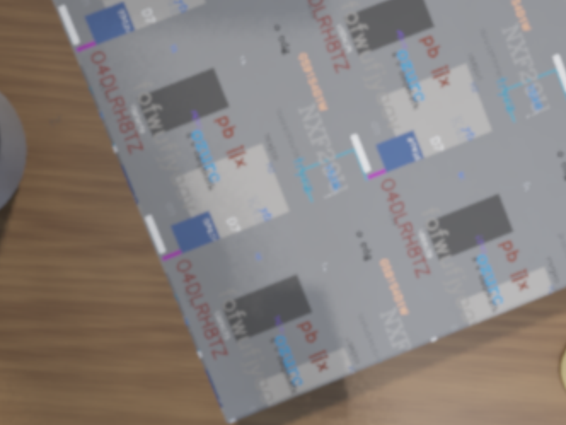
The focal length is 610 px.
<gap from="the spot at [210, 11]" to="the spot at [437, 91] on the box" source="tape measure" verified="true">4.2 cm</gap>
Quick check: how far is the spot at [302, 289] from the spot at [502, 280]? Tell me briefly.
3.6 cm
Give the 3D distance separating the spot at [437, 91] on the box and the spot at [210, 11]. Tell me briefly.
I get 4.2 cm.
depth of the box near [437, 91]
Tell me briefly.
11 cm from the camera.
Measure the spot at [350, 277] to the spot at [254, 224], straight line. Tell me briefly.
Straight line: 1.9 cm.
